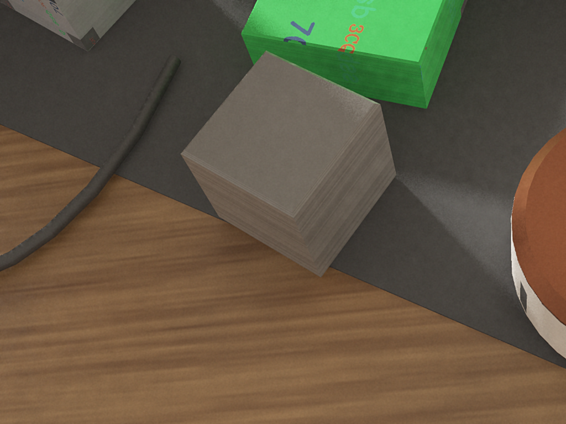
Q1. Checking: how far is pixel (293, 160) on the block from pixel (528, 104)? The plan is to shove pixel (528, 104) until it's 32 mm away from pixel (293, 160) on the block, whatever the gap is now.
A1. 99 mm.

